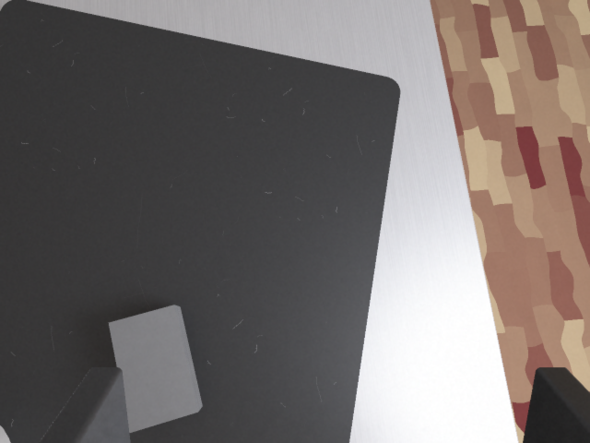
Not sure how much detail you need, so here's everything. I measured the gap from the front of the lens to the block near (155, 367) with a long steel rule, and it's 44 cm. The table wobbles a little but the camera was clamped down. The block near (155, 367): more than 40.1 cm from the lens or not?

yes

